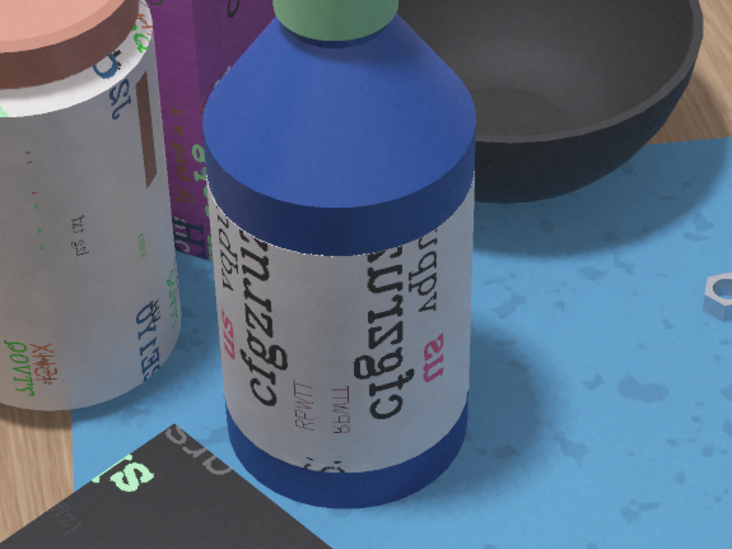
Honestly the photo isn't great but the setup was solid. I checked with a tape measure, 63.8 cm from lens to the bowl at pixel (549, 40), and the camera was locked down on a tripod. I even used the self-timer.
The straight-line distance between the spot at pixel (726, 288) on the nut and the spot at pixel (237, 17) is 14.4 cm.
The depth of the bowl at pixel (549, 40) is 63.8 cm.
